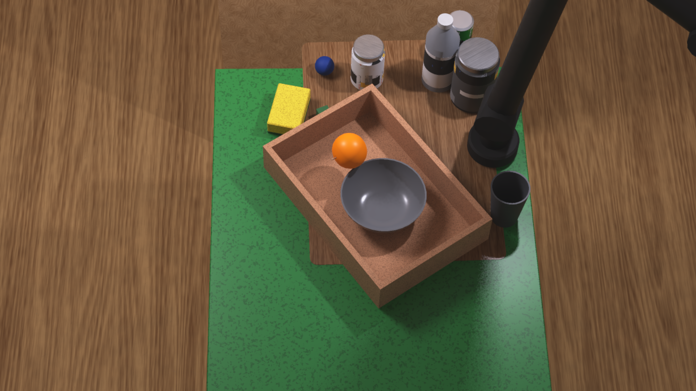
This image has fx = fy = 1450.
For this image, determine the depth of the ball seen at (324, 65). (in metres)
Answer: About 2.93 m.
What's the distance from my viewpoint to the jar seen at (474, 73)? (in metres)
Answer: About 2.81 m.
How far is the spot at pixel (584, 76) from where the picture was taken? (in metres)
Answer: About 3.96 m.
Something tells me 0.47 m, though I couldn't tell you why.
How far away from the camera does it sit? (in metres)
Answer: About 3.96 m.
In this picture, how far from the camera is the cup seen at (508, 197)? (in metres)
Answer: About 2.79 m.
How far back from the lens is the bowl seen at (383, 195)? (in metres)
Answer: About 2.81 m.
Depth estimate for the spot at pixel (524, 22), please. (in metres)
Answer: About 2.51 m.
